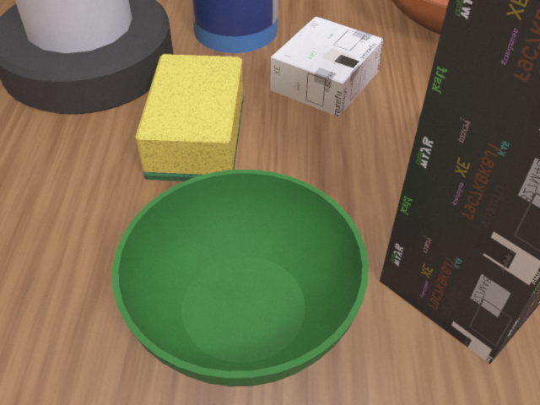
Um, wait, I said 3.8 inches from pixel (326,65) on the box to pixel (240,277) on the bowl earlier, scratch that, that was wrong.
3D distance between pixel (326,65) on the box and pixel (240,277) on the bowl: 6.7 inches
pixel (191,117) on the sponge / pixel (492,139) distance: 7.6 inches
